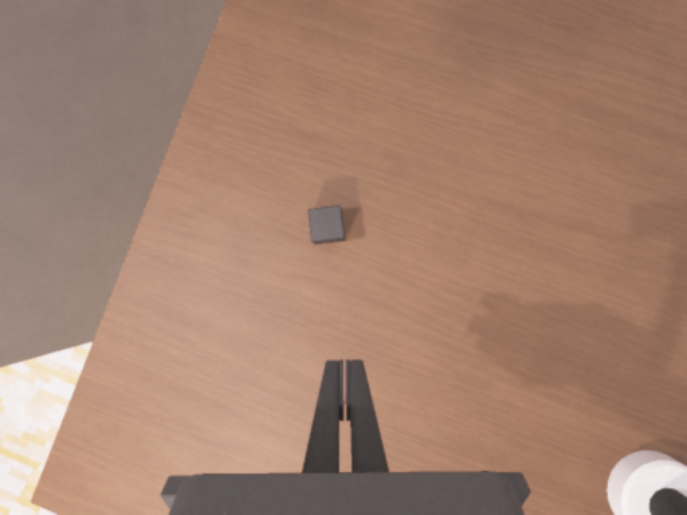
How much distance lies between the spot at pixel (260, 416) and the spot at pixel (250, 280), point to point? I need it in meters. 0.16 metres
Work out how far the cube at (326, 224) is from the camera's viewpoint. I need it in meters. 0.31 metres
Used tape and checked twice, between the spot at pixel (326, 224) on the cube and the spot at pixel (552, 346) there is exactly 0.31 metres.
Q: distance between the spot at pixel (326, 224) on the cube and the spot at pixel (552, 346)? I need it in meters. 0.31 metres
